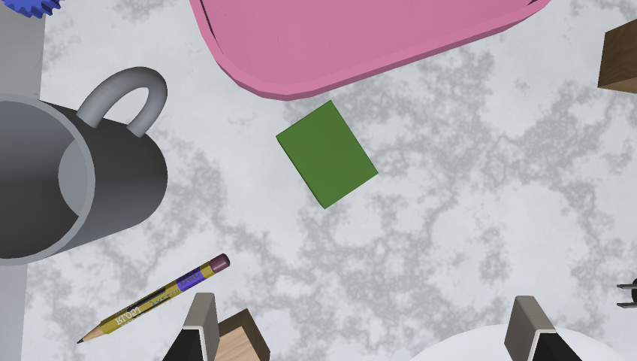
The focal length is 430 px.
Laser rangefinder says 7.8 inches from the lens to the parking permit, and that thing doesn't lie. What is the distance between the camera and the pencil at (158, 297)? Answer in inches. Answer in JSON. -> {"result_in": 10.8}
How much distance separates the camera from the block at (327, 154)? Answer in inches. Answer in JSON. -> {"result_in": 9.5}
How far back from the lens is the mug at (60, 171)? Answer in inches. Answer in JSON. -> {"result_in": 10.7}
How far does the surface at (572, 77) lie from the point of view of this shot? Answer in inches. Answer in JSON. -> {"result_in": 11.7}
